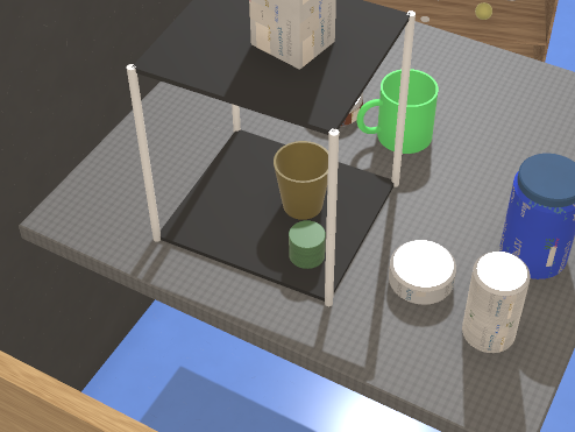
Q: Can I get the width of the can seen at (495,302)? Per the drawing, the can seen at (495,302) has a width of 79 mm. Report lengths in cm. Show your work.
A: Actual span = 7.9 cm, as given
Answer: 7.9 cm
